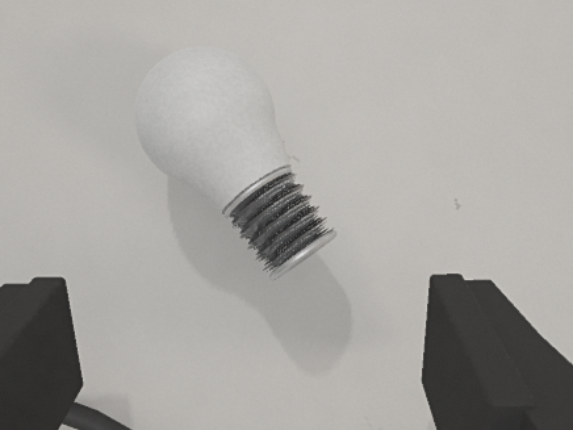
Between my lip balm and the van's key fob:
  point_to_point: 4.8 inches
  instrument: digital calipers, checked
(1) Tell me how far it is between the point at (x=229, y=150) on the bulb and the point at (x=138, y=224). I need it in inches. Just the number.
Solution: 1.4
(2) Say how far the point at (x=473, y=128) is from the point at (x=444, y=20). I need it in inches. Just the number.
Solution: 1
